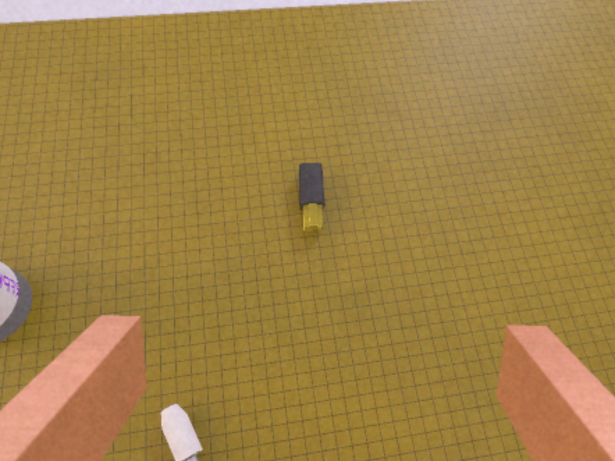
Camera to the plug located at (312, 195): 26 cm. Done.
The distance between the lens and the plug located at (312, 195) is 26 cm.
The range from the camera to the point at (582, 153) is 29.3 cm.
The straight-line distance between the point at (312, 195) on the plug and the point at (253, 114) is 7.3 cm.
